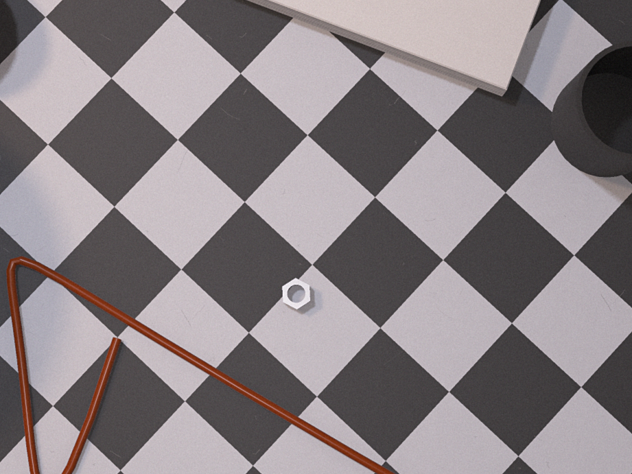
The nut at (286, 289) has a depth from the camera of 76 centimetres.
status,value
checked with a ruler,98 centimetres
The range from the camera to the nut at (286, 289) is 98 centimetres.
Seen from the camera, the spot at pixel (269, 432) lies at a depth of 98 centimetres.
